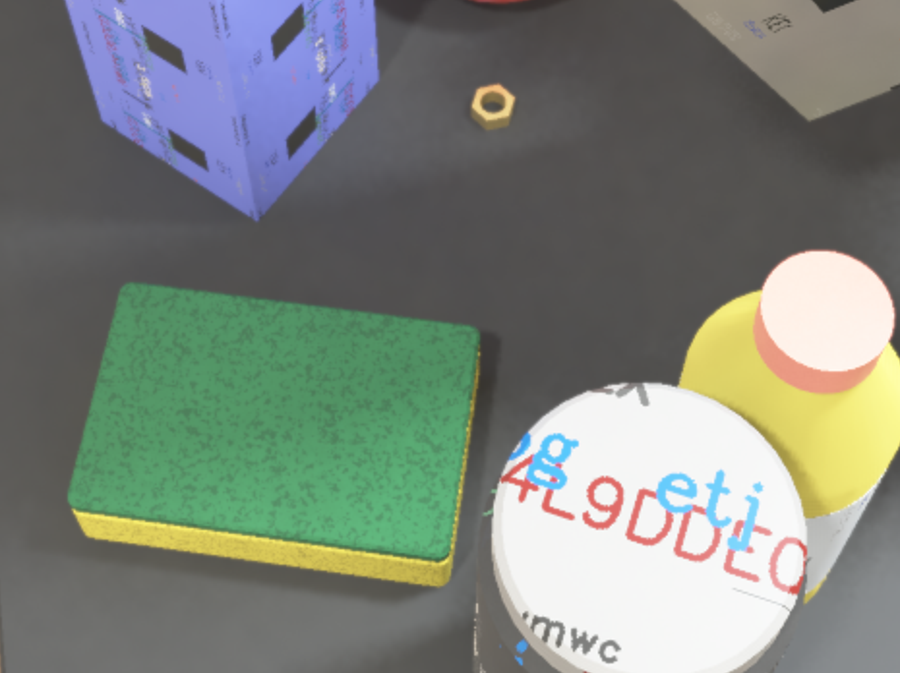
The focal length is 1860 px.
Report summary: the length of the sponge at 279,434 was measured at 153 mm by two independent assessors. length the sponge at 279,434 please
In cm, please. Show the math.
True size ≈ 15.3 cm (from the question)
So the length is 15.3 cm.
